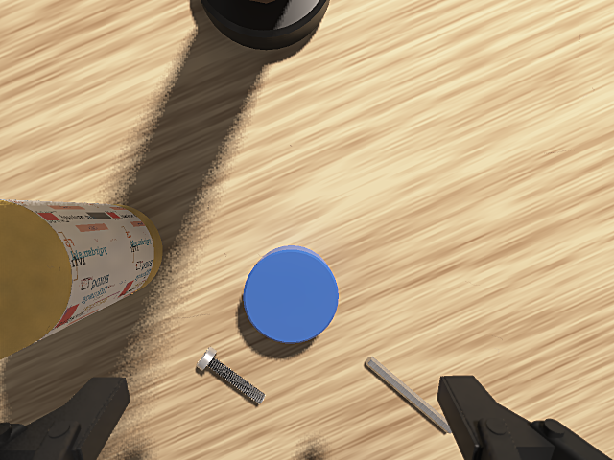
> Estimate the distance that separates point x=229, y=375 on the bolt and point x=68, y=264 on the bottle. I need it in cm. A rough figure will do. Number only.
13
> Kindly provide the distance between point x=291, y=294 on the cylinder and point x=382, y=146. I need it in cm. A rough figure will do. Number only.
12
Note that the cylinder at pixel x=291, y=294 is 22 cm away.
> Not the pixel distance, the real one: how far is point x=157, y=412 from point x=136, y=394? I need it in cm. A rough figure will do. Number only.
2
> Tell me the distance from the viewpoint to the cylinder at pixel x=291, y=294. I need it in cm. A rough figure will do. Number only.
22
